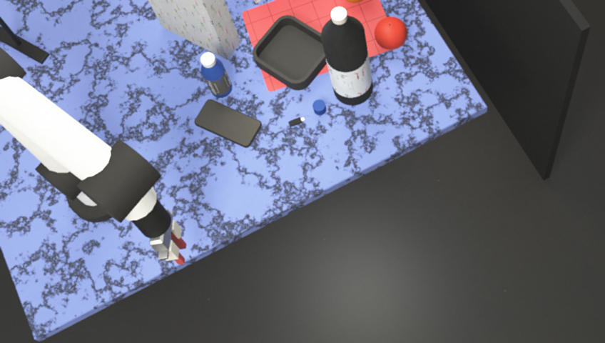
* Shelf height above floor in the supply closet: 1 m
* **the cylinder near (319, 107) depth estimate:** 2.1 m
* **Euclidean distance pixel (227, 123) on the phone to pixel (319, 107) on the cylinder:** 0.2 m
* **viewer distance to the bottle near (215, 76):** 2.1 m
